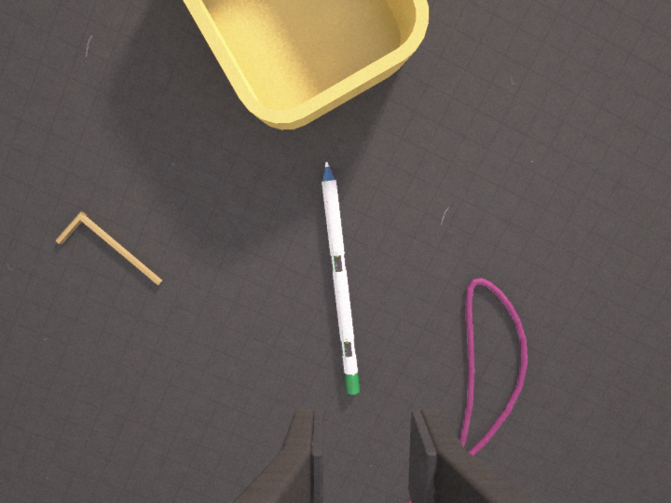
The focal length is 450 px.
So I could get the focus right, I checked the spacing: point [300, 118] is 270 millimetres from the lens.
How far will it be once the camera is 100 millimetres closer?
It works out to 170 millimetres.
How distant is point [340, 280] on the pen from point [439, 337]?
Straight line: 94 millimetres.
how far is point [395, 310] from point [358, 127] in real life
141 millimetres
